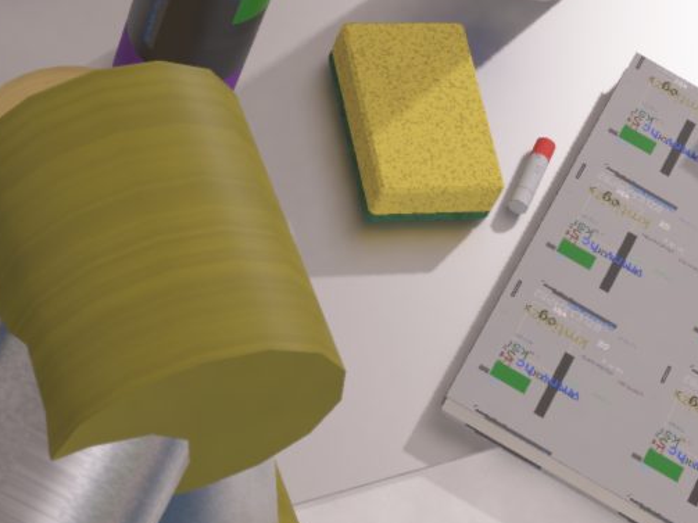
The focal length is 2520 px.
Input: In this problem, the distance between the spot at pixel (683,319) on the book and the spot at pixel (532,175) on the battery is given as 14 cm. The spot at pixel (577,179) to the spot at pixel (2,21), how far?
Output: 39.4 cm
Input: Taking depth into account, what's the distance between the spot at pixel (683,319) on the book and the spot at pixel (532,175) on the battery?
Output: 14 cm
